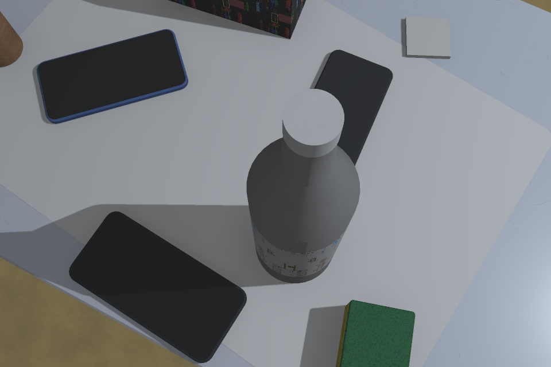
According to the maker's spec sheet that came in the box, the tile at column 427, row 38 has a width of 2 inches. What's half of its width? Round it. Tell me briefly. That would be 1 inch.
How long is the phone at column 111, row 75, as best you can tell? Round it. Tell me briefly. It's 6 inches long.
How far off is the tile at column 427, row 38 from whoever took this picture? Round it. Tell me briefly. The camera is 27 inches from the tile at column 427, row 38.
